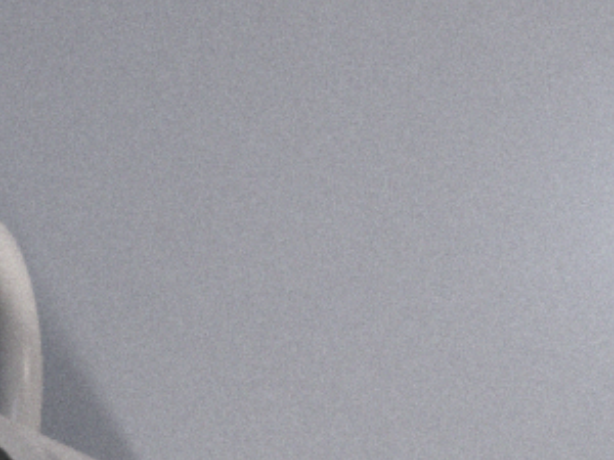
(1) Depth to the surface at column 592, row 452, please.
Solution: Estimated at 222 mm.
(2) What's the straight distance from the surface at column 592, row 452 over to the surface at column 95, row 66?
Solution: My estimate is 134 mm.
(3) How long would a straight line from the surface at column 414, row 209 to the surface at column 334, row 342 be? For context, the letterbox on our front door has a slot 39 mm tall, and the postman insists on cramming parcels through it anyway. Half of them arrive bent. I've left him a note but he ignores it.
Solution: roughly 33 mm
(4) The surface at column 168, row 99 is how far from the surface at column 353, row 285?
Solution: It comes to 59 mm.
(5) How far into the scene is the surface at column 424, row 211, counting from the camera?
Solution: The depth is 240 mm.
